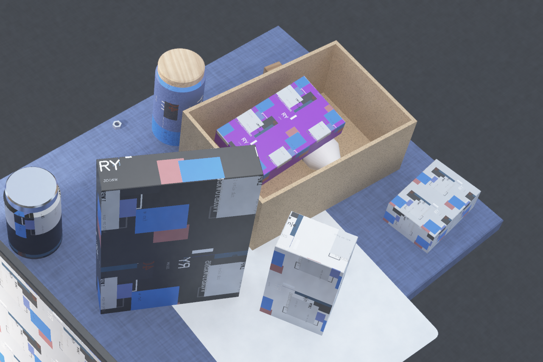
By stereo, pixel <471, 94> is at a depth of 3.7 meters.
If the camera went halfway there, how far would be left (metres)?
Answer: 1.85 meters
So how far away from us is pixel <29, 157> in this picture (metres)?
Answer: ~3.28 meters
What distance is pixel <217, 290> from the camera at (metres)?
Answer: ~2.03 meters
